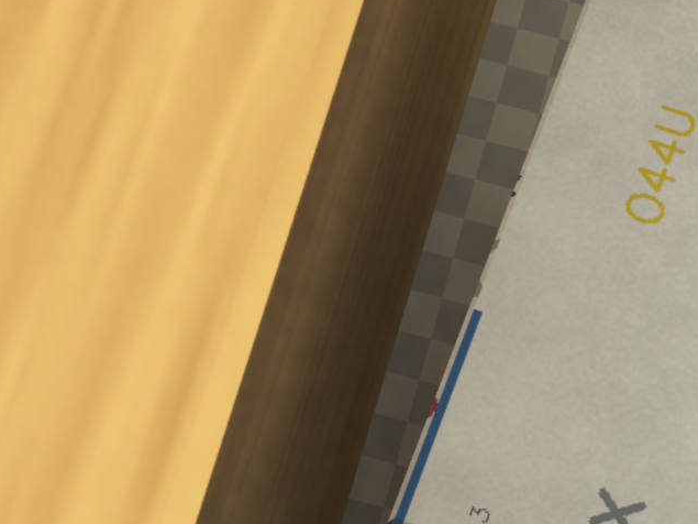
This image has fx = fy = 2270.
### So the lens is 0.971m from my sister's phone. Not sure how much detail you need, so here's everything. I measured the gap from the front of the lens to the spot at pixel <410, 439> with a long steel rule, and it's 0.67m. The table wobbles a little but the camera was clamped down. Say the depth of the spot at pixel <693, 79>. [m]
0.432

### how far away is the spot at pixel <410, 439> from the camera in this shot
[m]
0.67

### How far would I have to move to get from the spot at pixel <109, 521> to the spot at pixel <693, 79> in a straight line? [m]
0.163

